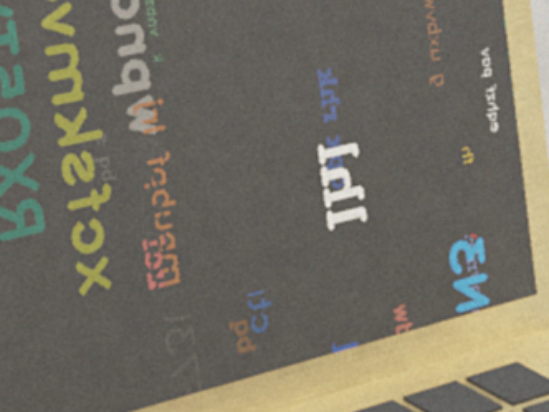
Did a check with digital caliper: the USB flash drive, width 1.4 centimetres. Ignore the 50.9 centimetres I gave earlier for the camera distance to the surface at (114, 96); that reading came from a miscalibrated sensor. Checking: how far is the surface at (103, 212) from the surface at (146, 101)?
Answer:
2.6 centimetres
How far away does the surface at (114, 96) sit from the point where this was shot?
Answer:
57 centimetres
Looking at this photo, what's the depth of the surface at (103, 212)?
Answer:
57 centimetres
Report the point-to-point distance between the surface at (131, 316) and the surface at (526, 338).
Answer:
11.4 centimetres
